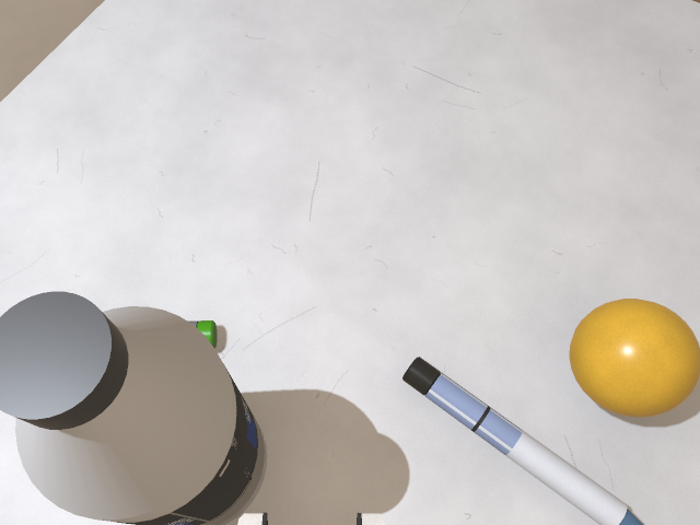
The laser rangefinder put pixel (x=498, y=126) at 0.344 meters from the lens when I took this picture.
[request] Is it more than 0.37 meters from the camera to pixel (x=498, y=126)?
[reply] no
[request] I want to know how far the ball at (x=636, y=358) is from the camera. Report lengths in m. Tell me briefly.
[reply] That's 0.242 meters.
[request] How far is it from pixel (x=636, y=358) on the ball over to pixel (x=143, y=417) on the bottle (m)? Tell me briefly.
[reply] It comes to 0.188 meters.
